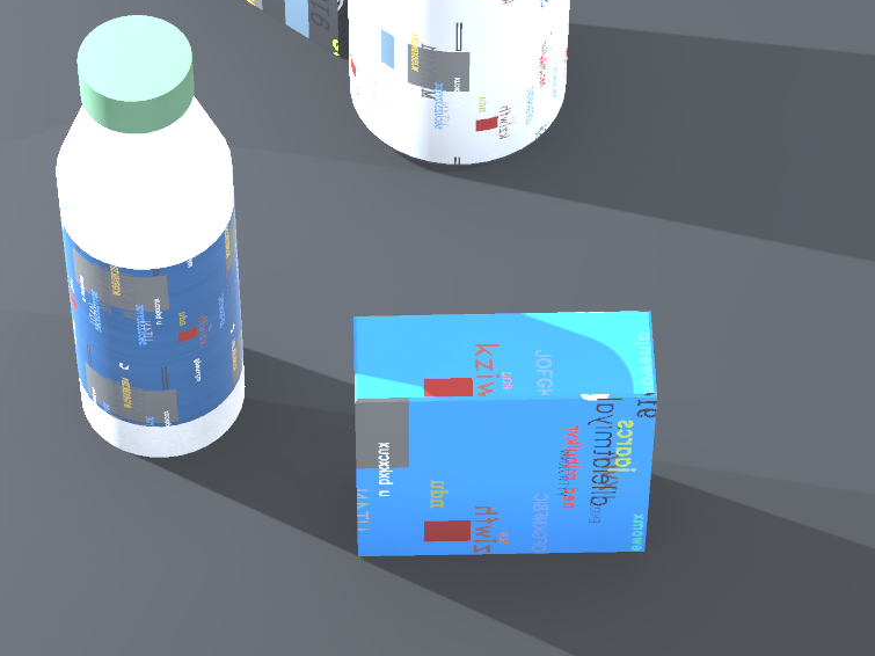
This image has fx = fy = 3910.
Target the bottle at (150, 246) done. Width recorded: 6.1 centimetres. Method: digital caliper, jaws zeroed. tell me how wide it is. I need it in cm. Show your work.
Real size: about 6.1 cm, as given
No estimate is needed, so the answer is 6.1 cm.
